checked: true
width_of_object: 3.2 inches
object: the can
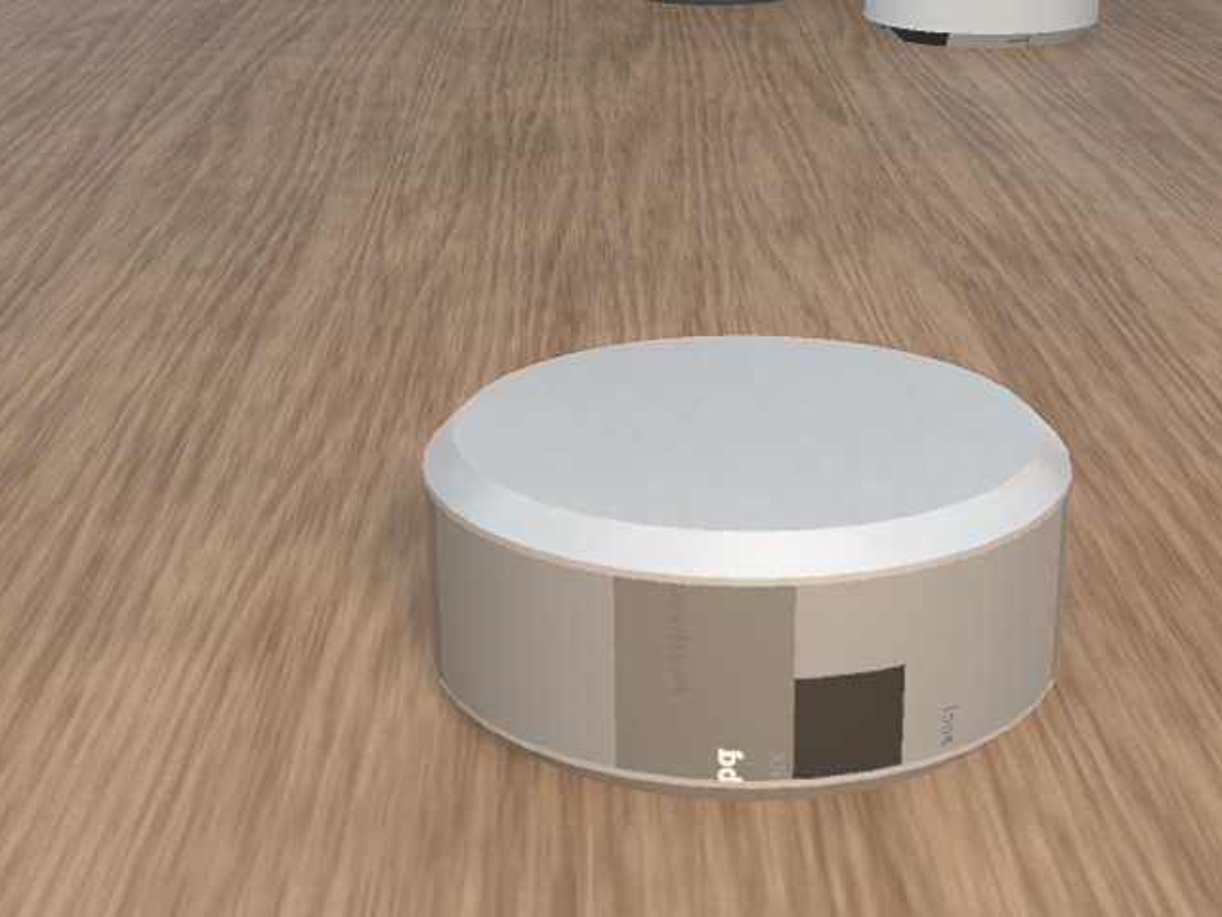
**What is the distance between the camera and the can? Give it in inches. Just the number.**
9.7

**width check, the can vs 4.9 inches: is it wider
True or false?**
False.

